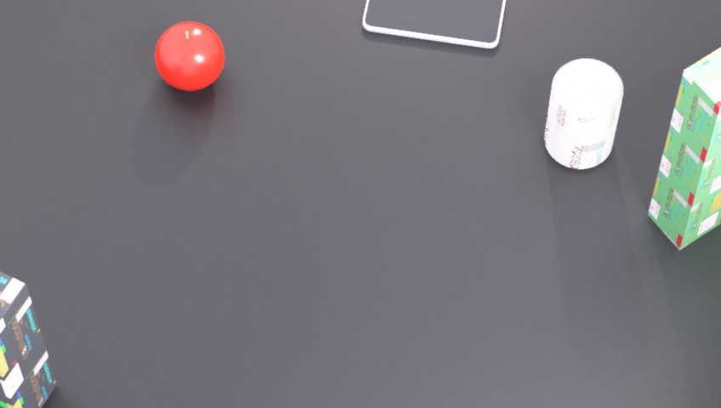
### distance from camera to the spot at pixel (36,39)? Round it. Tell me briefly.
Maybe 2.2 m.

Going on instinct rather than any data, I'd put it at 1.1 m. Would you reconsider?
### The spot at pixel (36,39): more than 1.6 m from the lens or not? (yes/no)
yes

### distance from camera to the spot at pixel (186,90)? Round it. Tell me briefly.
The camera is 2.2 m from the spot at pixel (186,90).

